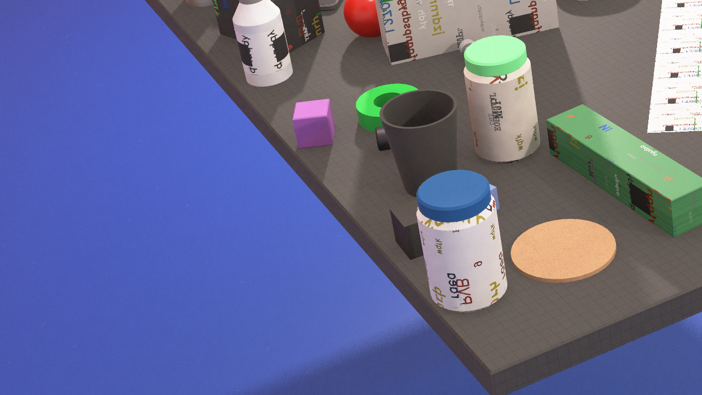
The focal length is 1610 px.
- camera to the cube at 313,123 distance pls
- ~166 centimeters.
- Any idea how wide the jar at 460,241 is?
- ~7 centimeters.
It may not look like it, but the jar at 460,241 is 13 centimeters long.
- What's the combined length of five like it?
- 65 centimeters.
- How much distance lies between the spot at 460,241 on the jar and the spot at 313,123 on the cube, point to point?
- ~39 centimeters.
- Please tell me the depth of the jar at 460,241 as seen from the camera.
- ~143 centimeters.
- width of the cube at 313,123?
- ~4 centimeters.
